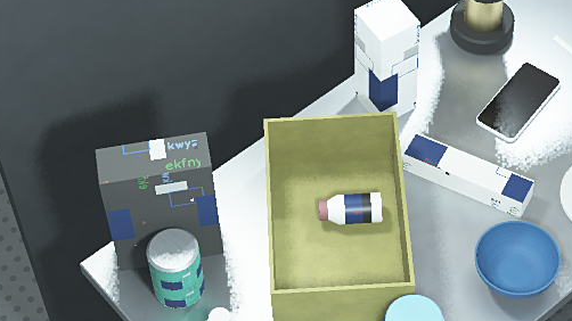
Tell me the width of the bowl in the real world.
0.12 meters.
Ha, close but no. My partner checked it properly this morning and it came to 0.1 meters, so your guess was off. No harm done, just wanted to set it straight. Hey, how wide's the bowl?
0.1 meters.
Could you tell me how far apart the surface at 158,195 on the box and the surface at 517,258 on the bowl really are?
0.44 meters.
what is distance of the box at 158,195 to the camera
1.72 meters.
